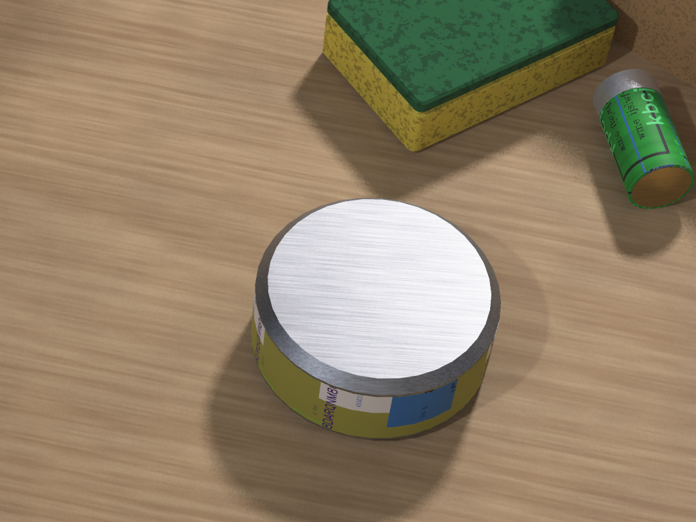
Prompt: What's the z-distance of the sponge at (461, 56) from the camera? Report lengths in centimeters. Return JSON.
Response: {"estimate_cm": 72.1}

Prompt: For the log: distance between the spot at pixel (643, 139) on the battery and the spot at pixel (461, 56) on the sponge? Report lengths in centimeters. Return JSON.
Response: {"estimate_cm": 7.6}

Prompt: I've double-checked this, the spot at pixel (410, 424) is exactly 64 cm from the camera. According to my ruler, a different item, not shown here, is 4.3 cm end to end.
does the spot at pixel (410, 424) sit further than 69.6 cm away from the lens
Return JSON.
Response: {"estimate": false}

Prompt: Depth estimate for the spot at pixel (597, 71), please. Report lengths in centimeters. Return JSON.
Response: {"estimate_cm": 76.9}

